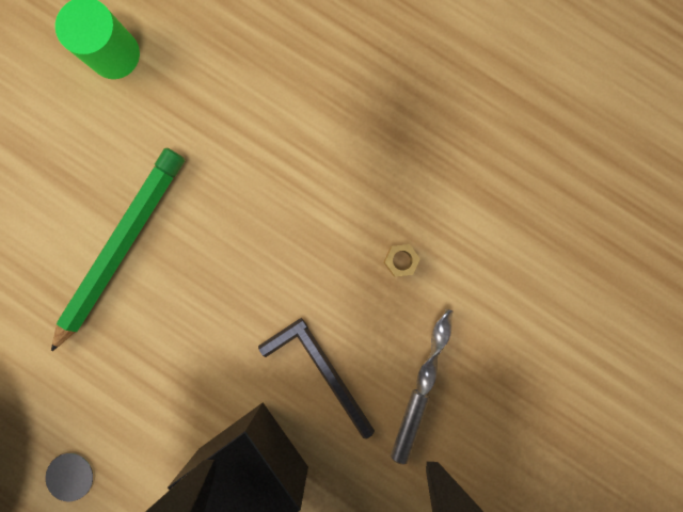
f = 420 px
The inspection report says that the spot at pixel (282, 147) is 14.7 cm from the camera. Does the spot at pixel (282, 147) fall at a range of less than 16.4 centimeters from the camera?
yes
